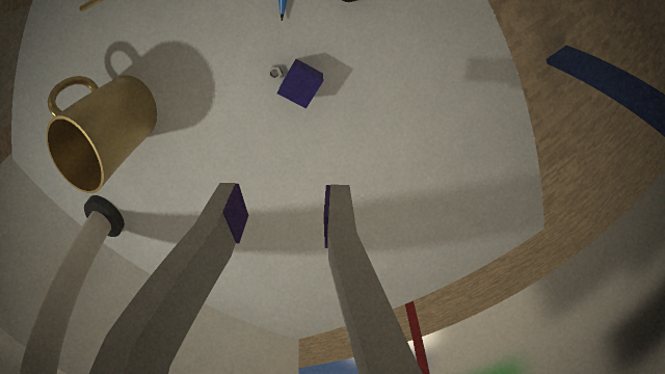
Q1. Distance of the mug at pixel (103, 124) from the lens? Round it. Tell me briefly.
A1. I'd estimate 16 centimeters.

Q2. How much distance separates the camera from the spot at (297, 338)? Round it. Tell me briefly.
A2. 70 centimeters or so.

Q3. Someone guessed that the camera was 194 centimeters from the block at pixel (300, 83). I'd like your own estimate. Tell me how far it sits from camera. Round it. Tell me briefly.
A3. The depth is 22 centimeters.

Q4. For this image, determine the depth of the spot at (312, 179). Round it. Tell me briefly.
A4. Its depth is about 32 centimeters.

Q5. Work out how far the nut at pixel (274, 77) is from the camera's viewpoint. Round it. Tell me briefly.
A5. The camera is 23 centimeters from the nut at pixel (274, 77).

